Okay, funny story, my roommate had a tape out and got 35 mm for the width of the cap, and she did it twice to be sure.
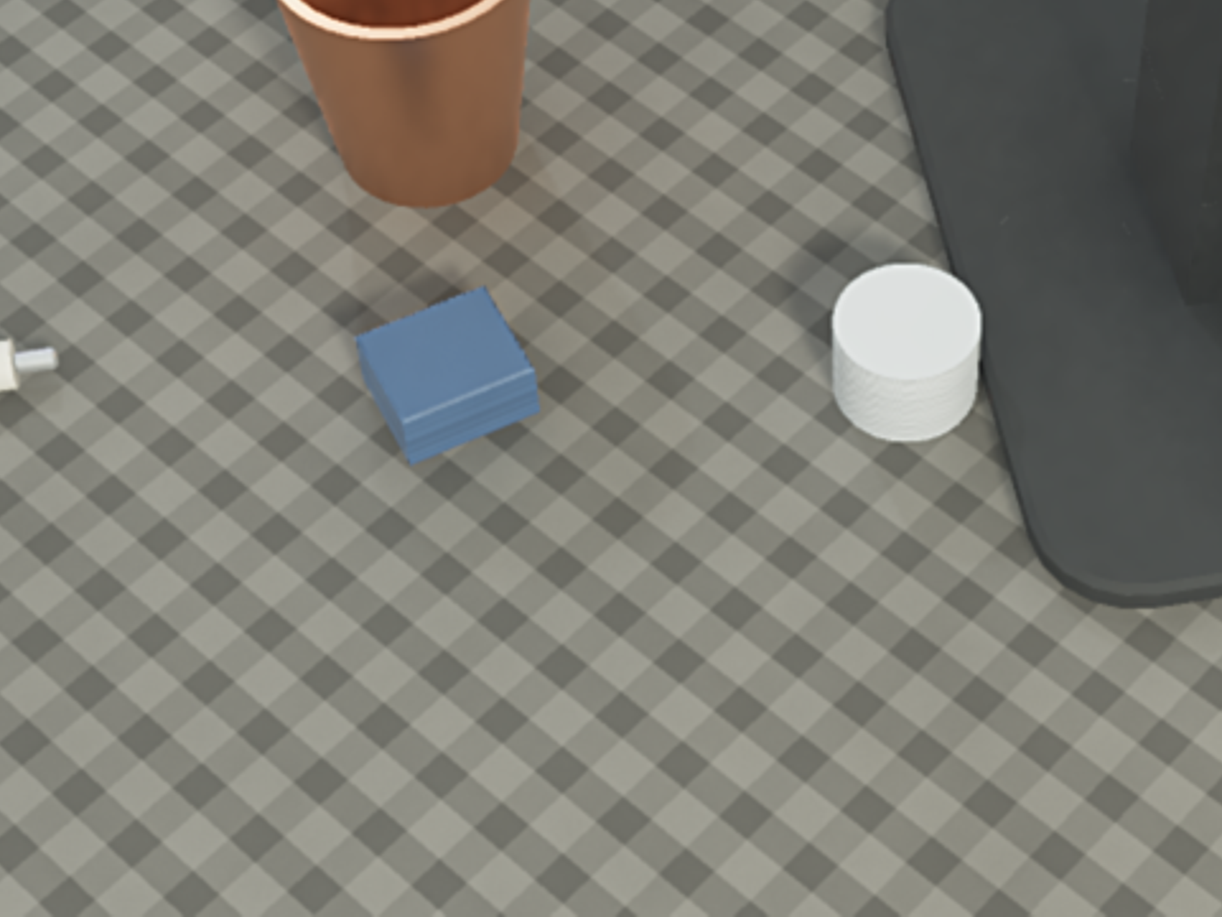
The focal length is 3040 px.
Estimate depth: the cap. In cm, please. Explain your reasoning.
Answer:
True size ≈ 3.5 cm, as given
Endpoints: (833, 352), (976, 352)
Apparent size = 976 − 833 = 143 px
Distance = focal length × true size ÷ apparent size = 3040 × 3.5 ÷ 143 = 74.4 cm
